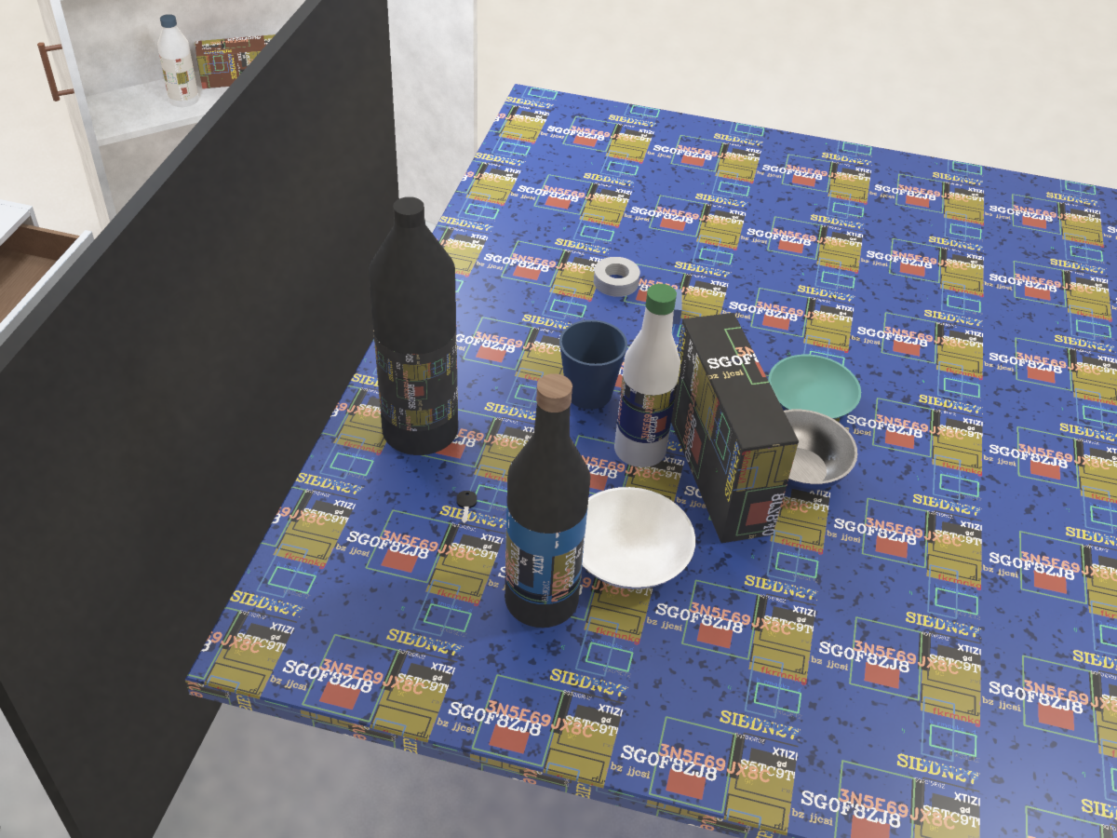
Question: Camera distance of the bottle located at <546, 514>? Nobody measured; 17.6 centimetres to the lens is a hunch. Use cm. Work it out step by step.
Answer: Physical size ≈ 7.3 cm
Endpoints: (507, 499), (587, 501)
Size in pixels = √((587 - 507)² + (501 - 499)²) = 80 px
Focal length ≈ 1200 px
Distance from the camera = focal length · physical size / size in pixels = 1200 · 7.3 / 80 = 109.5 cm
